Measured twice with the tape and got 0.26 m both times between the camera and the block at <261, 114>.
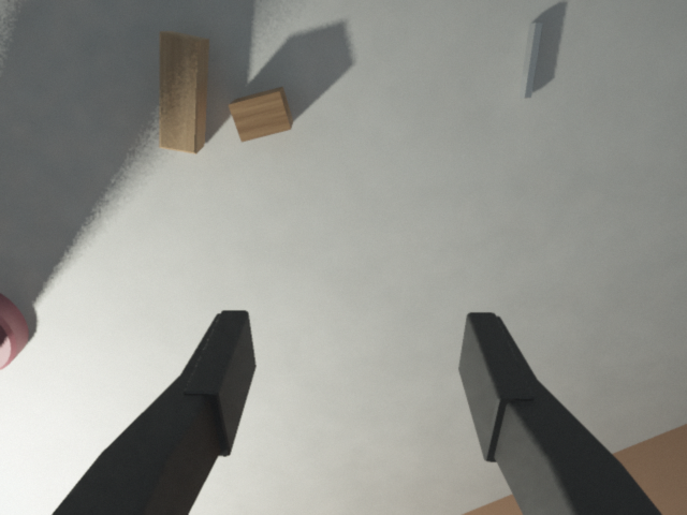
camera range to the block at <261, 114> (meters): 0.26
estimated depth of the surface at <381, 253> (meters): 0.334
